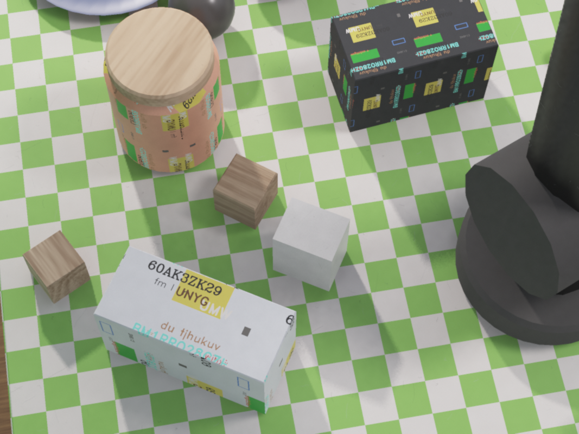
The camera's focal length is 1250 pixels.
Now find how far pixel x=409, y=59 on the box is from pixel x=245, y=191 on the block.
Around 16.4 centimeters, point to point.
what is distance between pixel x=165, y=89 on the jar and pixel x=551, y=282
I'd say 31.2 centimeters.
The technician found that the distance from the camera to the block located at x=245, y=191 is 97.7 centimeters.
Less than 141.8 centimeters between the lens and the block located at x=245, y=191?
Yes.
